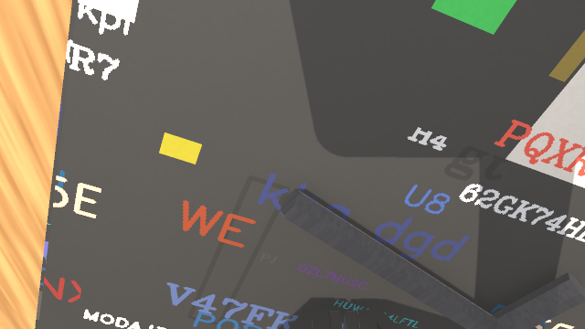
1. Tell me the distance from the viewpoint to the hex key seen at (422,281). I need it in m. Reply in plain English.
Measured from the camera, the hex key seen at (422,281) is 0.091 m away.
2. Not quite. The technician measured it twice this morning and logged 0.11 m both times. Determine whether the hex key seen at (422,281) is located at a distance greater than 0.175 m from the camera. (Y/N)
N
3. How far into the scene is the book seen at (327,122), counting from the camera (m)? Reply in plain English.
The range from the camera to the book seen at (327,122) is 0.091 m.
